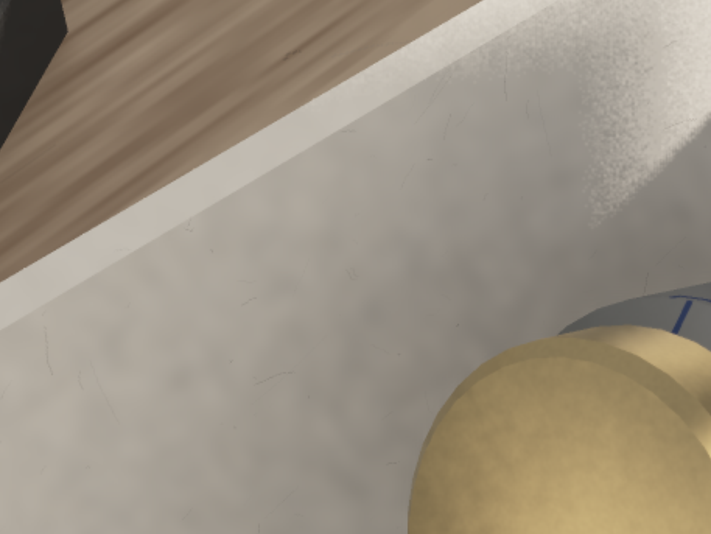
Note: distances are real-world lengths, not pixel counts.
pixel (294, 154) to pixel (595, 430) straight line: 56 mm
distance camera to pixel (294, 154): 370 mm
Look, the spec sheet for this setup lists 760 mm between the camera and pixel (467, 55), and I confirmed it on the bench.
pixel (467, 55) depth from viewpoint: 760 mm
